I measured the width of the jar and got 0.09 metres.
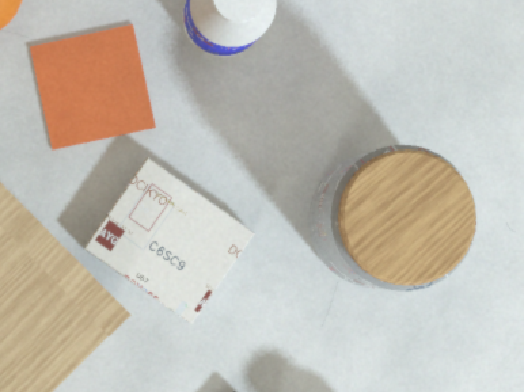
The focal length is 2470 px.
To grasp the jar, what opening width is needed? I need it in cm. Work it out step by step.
Actual size = 9.0 cm (given)
Answer: 9.0 cm
